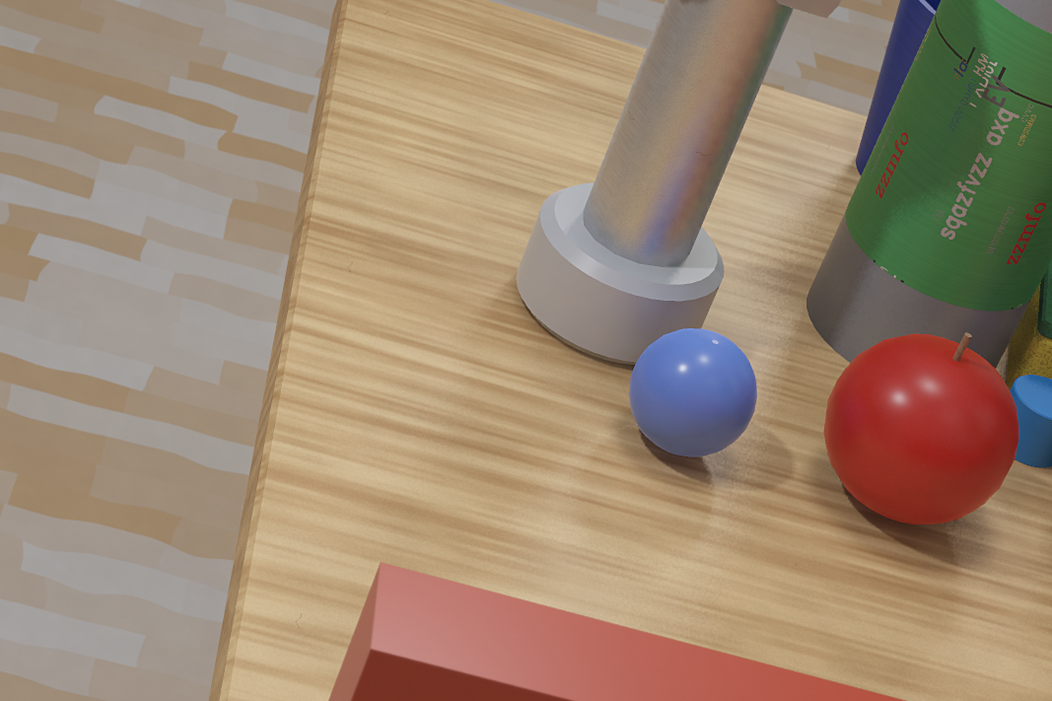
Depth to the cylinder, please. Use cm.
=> 97.2 cm
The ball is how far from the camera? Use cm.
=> 88.5 cm
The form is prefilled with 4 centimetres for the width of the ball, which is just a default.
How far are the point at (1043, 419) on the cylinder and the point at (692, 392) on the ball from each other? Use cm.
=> 15.4 cm
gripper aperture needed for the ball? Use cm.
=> 4.2 cm
